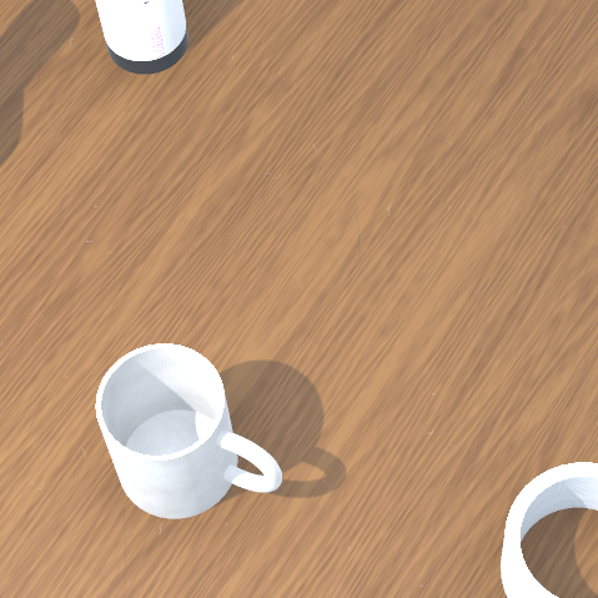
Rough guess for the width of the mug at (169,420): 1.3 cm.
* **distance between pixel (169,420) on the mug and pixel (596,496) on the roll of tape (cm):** 25.9
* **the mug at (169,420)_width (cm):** 7
